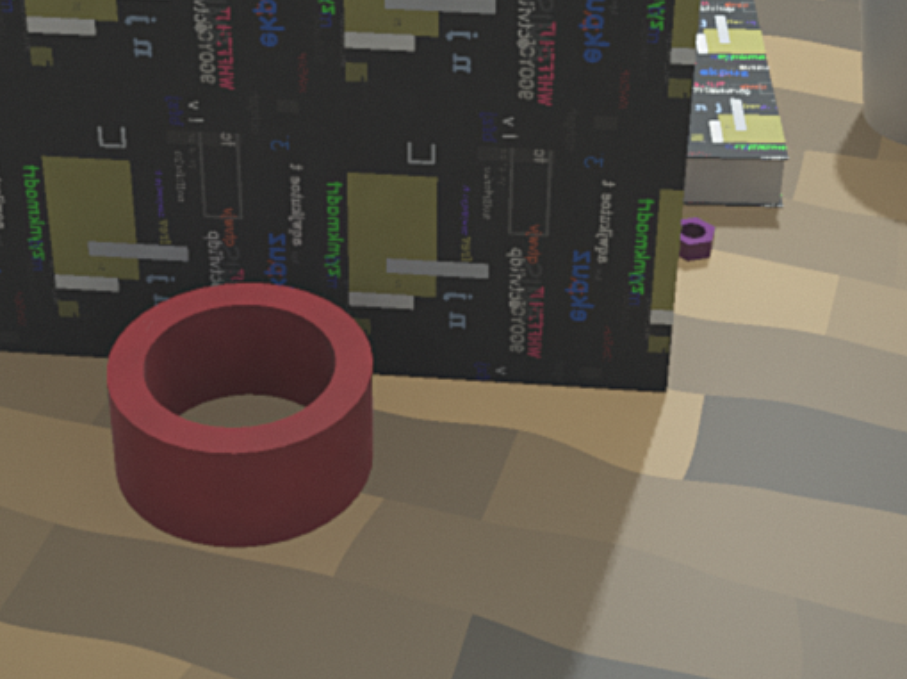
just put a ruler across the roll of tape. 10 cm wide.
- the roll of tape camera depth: 76.5 cm.
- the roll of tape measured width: 10 cm.
